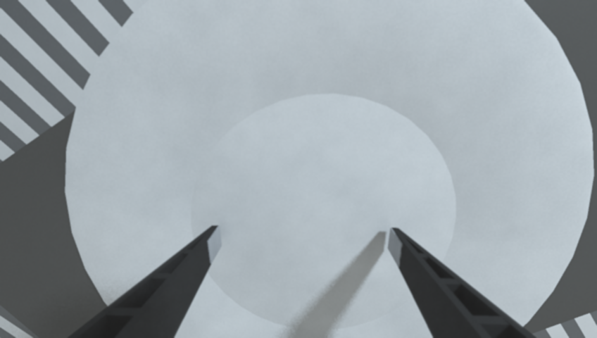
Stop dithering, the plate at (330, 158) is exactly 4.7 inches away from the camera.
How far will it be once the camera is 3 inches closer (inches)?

1.7 inches

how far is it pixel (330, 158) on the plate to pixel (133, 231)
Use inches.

4.5 inches

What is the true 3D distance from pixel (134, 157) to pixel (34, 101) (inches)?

2.5 inches

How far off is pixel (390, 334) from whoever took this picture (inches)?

5.9 inches

